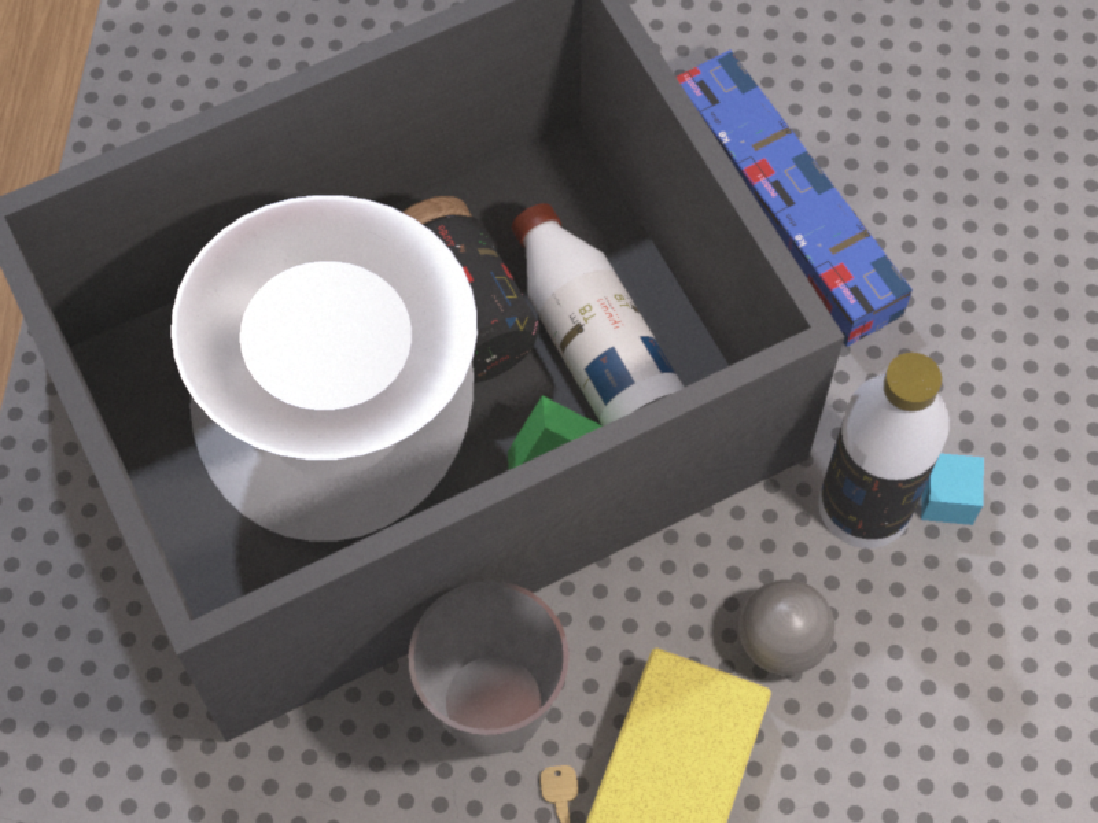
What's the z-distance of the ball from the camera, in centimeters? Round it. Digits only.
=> 114
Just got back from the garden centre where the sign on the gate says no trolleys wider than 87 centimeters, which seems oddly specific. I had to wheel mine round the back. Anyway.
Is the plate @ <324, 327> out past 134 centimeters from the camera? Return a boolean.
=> False
